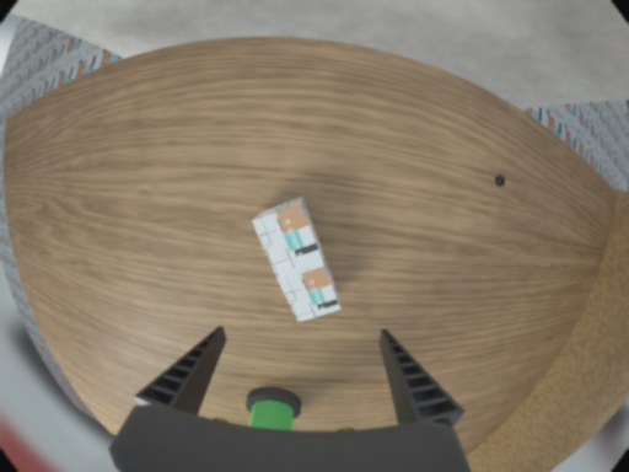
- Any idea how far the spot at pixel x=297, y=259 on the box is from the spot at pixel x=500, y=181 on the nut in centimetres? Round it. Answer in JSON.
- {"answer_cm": 26}
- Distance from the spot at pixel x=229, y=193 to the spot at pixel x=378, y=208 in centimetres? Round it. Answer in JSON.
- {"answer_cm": 15}
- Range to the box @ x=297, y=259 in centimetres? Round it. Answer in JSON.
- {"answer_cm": 21}
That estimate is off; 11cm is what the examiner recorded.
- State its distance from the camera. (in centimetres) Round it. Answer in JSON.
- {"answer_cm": 11}
